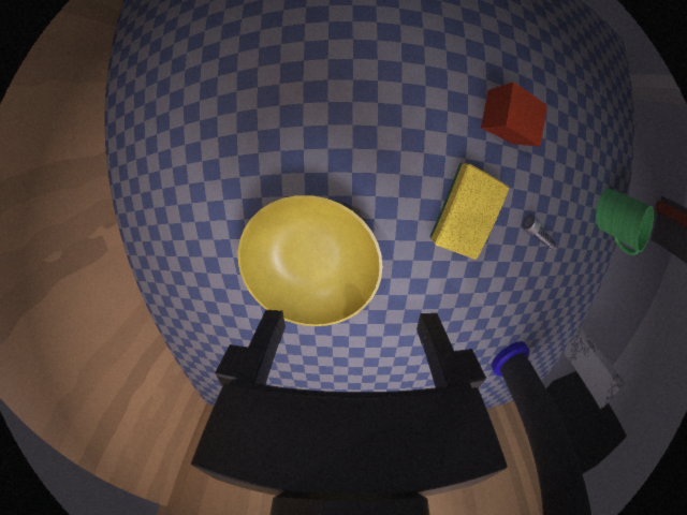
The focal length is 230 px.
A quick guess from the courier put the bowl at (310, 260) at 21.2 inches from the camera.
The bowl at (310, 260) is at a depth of 11.1 inches.
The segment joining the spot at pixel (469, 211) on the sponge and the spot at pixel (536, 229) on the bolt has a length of 4.5 inches.
